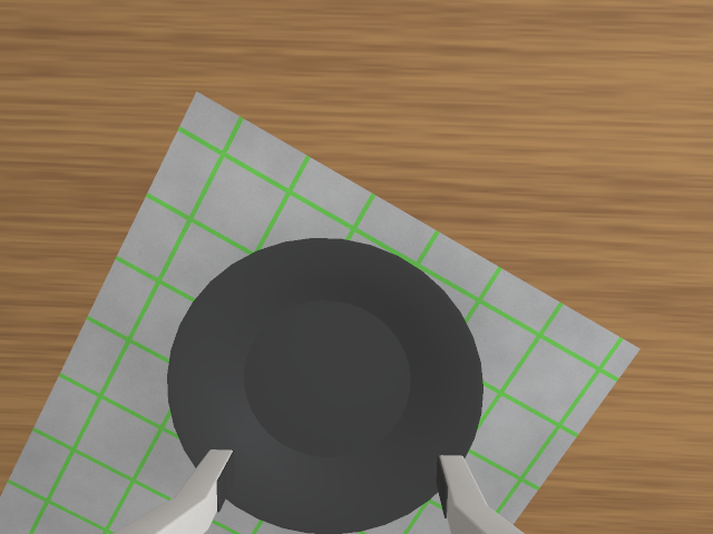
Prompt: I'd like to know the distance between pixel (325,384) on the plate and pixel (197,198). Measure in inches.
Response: 4.6

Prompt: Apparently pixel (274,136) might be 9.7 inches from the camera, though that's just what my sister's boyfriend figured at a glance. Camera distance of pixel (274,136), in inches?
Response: 9.5

